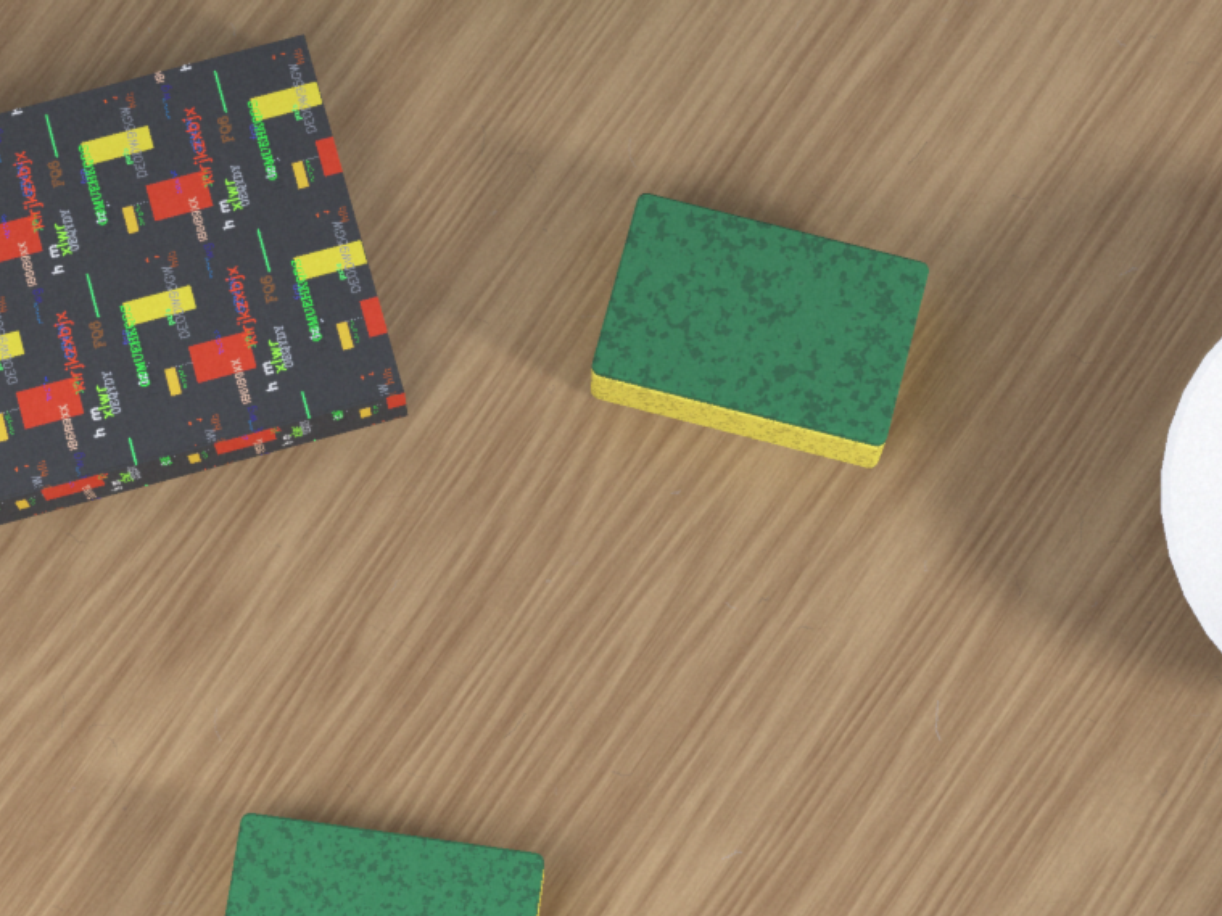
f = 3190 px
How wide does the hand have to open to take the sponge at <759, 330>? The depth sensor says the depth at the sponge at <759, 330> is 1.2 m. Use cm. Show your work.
Distance from the camera = 120.0 cm (your figure)
Edge pixels: (613, 293), (903, 366)
Apparent span = √((903 - 613)² + (366 - 293)²) = 299 px
Real span = distance from the camera · apparent span / focal length = 120.0 · 299 / 3190 = 11.2 cm
